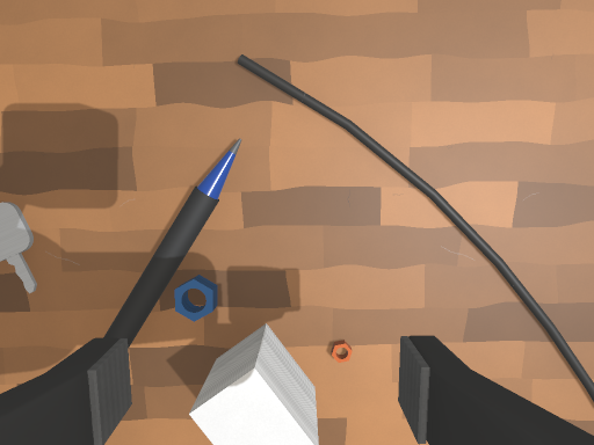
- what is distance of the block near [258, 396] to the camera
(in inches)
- 5.8 in
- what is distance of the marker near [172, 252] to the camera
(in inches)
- 7.1 in
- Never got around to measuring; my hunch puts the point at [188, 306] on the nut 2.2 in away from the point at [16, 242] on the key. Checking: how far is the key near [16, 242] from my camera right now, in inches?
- 7.5 in
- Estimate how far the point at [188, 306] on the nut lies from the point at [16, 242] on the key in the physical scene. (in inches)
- 3.8 in
